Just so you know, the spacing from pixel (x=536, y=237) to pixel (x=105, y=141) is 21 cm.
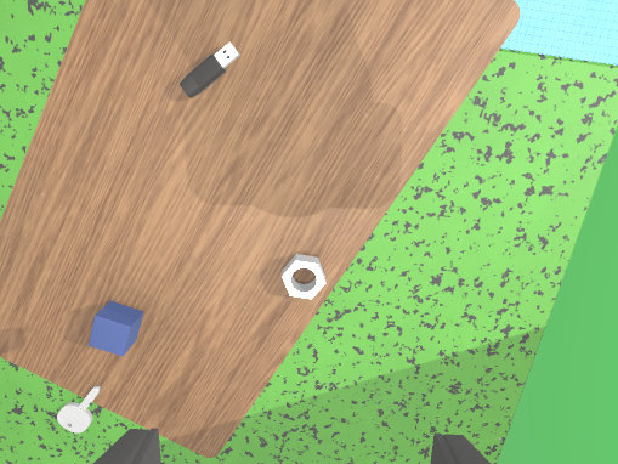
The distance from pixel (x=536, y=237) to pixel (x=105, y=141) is 21 cm.
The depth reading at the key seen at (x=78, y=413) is 22.6 cm.
